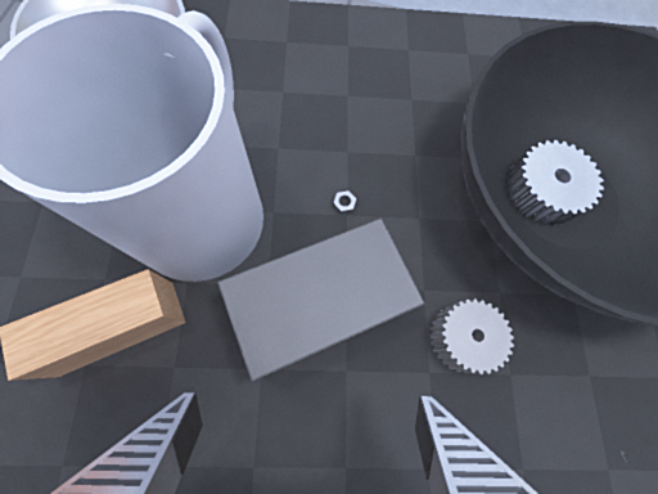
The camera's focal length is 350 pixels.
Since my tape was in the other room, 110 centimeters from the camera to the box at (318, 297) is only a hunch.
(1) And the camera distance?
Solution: The camera is 16.7 centimeters from the box at (318, 297).
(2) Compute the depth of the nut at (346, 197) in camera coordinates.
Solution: Depth: 22.5 centimeters.
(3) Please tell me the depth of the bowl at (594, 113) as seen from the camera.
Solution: The bowl at (594, 113) sits about 24.3 centimeters away.
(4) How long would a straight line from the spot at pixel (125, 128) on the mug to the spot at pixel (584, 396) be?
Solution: 29.1 centimeters or so.
